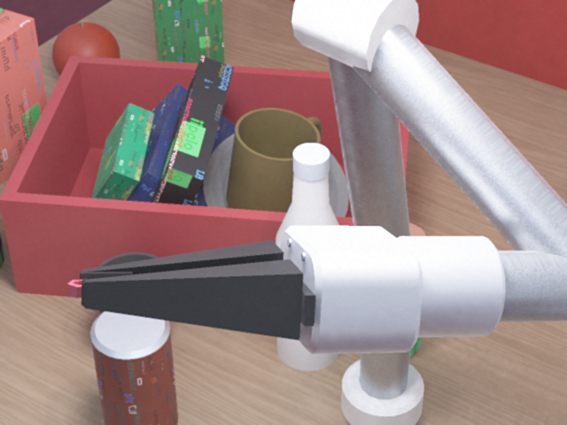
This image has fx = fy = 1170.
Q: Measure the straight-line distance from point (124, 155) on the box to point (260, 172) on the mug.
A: Around 14.1 centimeters
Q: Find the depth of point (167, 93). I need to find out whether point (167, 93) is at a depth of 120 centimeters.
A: Around 130.4 centimeters
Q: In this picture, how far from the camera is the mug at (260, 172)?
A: Around 112.5 centimeters
